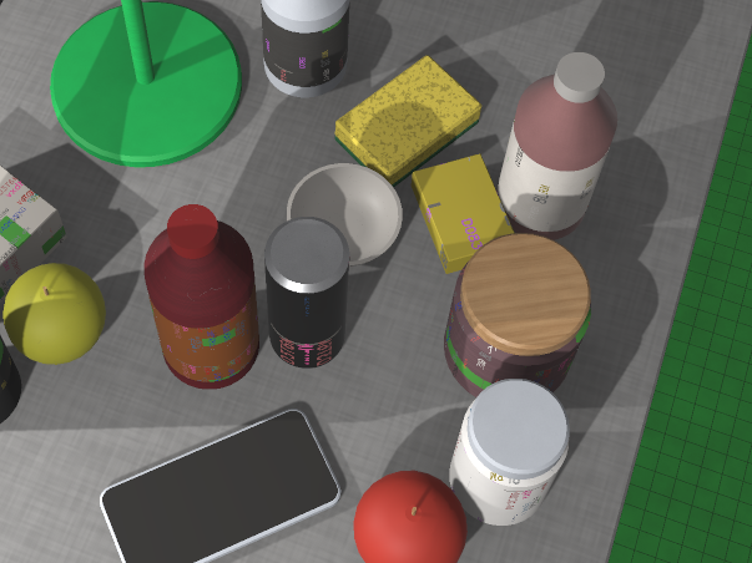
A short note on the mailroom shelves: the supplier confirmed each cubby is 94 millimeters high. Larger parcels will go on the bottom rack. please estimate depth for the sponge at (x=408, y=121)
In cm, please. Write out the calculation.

True size ≈ 6.5 cm
Edge pixels: (382, 87), (434, 156)
Apparent size = √((434 - 382)² + (156 - 87)²) = 86 px
Focal length ≈ 1400 px
Distance from the camera = focal length · true size / apparent size = 1400 · 6.5 / 86 = 105.8 cm
